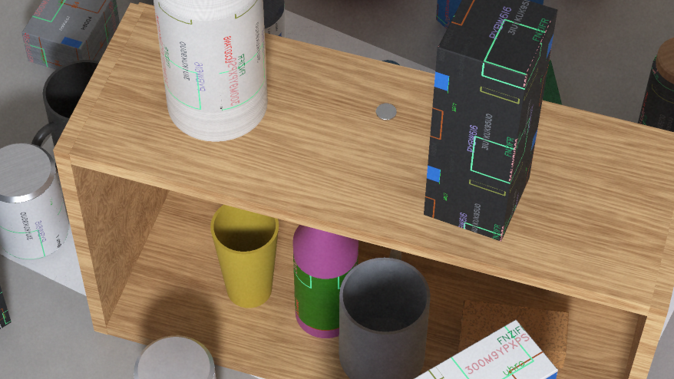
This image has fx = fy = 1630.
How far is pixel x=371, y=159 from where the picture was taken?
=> 139 centimetres
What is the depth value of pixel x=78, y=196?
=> 145 centimetres
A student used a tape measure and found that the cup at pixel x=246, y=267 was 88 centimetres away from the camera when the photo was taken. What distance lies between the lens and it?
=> 88 centimetres
